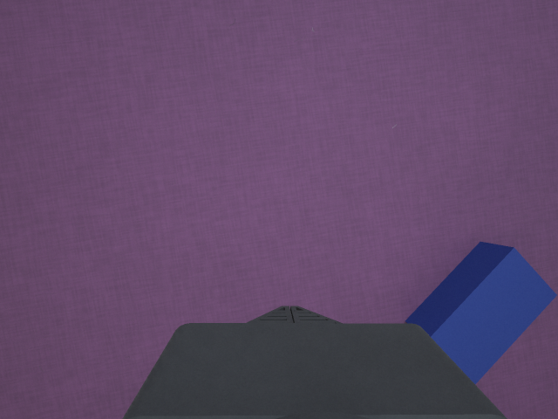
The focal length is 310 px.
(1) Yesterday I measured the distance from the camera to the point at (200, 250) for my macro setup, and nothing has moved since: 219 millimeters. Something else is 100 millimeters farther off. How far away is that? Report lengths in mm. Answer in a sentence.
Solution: That comes to 319 millimeters.
